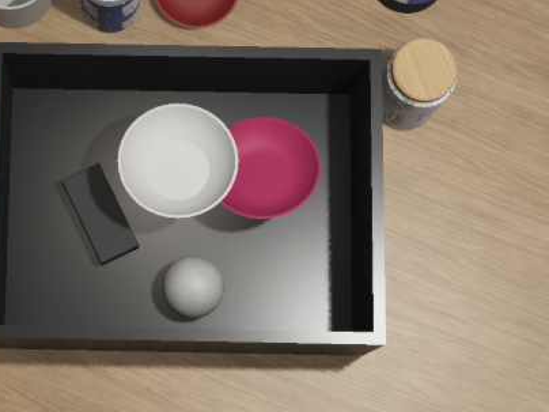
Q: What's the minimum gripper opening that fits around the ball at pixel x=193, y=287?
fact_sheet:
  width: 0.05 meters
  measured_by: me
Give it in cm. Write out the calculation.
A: True size ~ 5.0 cm, as given
So the width is 5.0 cm.
